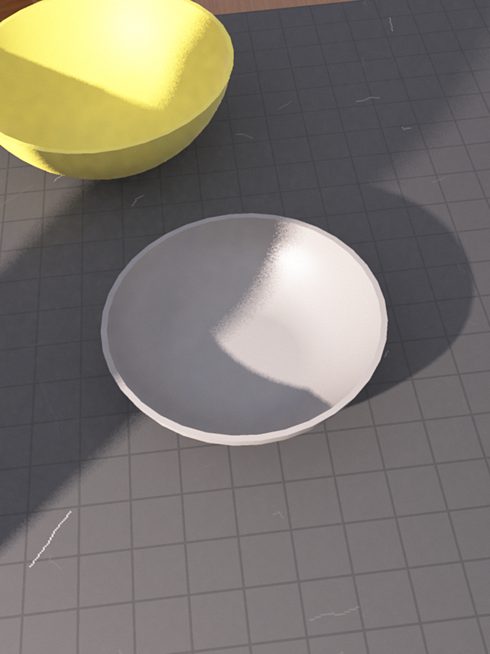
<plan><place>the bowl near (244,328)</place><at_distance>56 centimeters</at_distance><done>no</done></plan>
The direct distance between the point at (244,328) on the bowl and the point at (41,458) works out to 12.4 centimeters.
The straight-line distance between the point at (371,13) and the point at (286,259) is 26.9 centimeters.
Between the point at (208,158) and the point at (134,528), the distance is 25.3 centimeters.
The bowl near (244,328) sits 45.3 centimeters from the camera.
